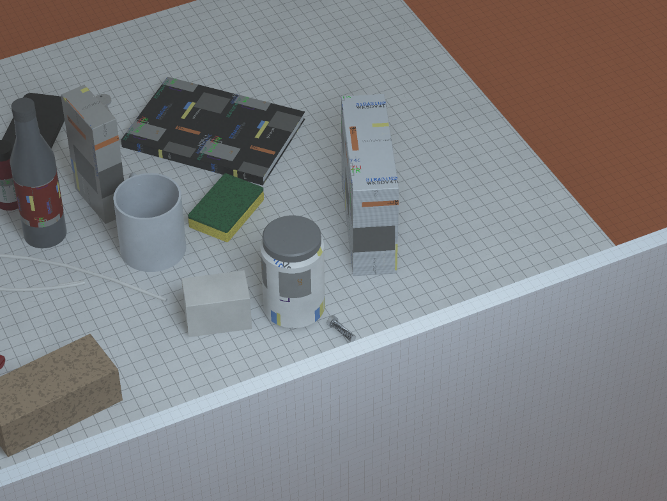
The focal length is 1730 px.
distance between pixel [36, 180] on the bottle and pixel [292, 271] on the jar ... 0.38 m.
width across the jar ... 0.08 m.
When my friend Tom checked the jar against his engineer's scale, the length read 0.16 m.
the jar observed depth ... 2.33 m.
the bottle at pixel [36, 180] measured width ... 0.06 m.
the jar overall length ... 0.16 m.
